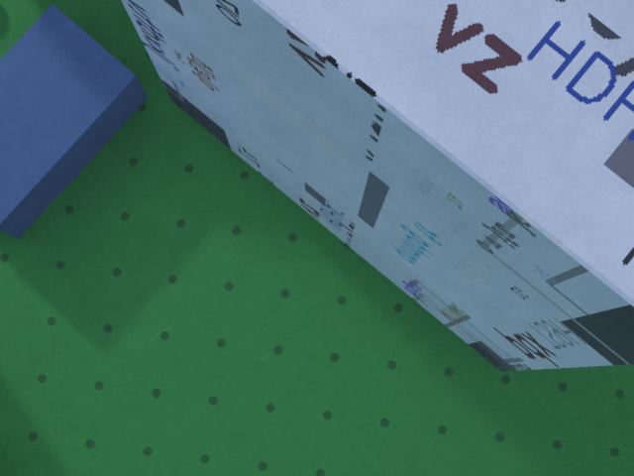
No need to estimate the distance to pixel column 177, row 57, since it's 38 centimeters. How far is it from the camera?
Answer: 38 centimeters.
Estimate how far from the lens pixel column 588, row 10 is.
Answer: 24 centimeters.
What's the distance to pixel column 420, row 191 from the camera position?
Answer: 29 centimeters.
